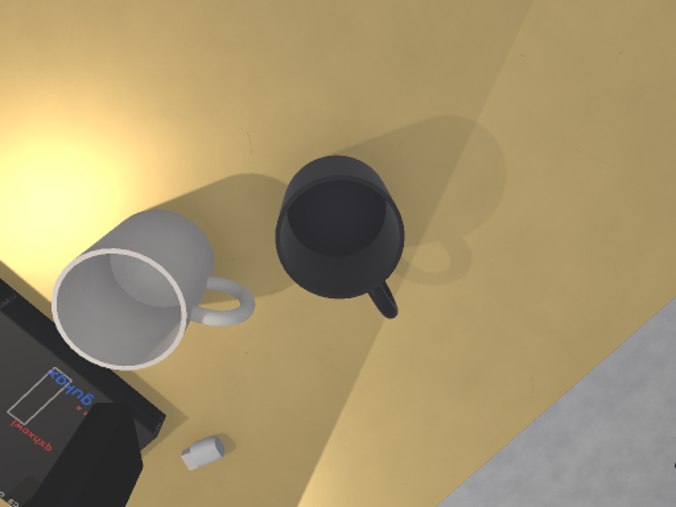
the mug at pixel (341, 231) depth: 40.7 cm.
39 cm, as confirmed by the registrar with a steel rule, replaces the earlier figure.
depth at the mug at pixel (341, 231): 39 cm.
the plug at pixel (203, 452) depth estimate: 43.1 cm.
